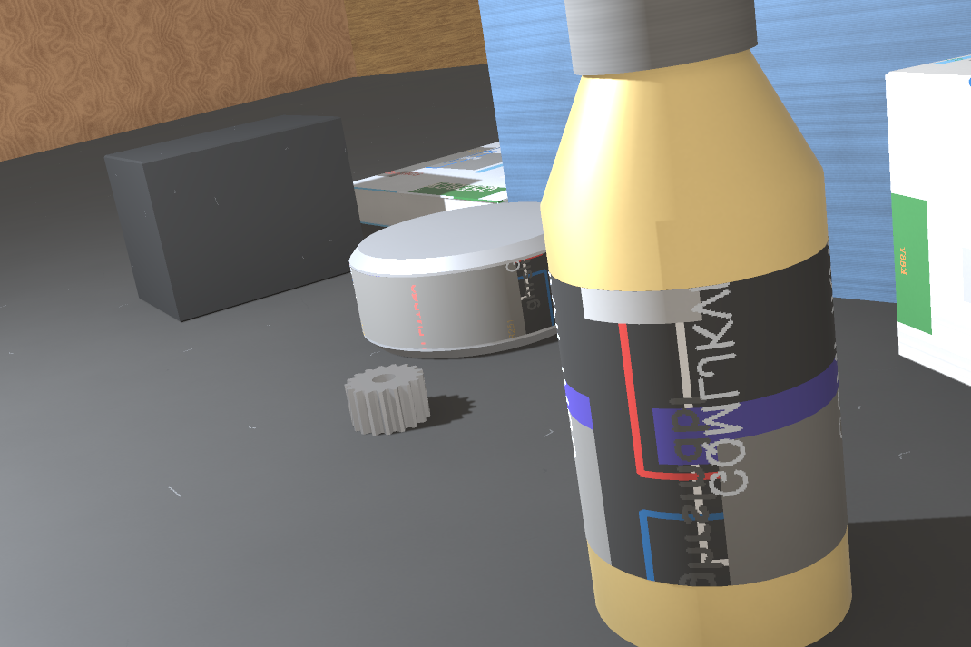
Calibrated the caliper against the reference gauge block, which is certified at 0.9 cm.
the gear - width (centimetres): 2.2
